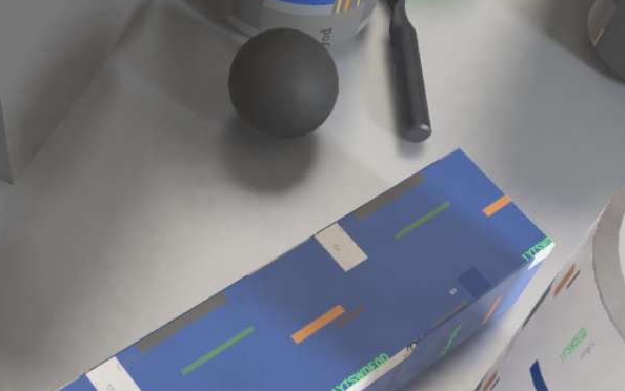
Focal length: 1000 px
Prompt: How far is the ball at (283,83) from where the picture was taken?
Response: 34.5 centimetres.

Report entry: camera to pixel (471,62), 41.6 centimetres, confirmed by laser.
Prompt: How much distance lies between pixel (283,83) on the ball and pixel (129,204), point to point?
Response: 6.7 centimetres.

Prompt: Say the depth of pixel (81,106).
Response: 37 centimetres.

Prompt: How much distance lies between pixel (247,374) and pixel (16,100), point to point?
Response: 11.8 centimetres.

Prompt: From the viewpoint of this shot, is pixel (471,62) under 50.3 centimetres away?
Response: Yes.

